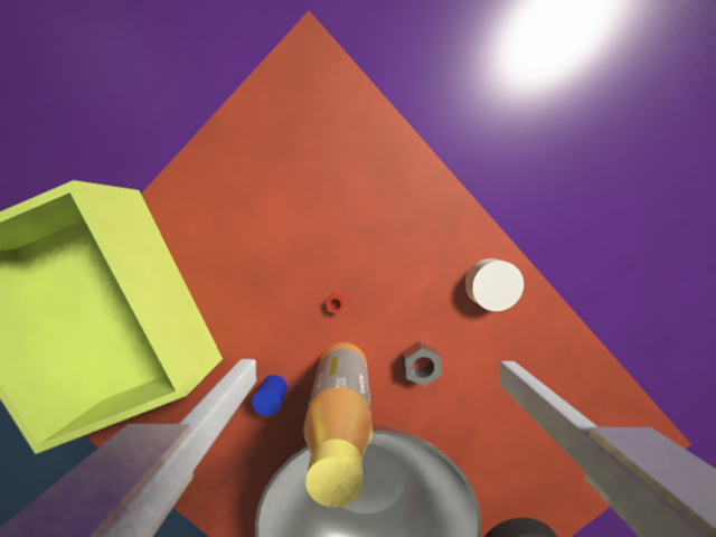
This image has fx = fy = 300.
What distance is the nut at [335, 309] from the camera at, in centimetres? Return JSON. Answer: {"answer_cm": 27.3}
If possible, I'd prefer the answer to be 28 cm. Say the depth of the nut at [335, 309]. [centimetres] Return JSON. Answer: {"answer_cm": 27.3}
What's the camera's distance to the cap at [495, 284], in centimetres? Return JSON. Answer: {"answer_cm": 25.9}
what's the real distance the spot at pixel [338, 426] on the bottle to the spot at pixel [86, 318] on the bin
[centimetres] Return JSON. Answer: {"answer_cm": 26.2}
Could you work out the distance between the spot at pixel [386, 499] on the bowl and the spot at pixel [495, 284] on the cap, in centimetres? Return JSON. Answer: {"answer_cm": 24.5}
